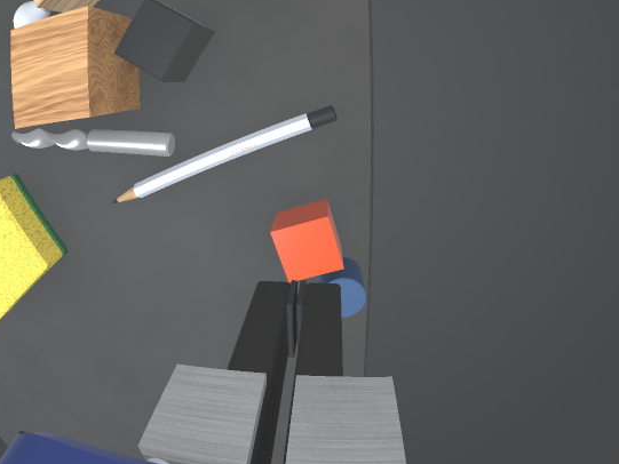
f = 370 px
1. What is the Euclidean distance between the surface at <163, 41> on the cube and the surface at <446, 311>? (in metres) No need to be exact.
1.26 metres
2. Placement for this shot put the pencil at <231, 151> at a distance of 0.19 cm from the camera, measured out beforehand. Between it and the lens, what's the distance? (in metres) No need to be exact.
About 0.19 metres, going by the photo. Is 0.19 cm a typo?
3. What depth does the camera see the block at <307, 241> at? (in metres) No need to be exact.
0.18 metres
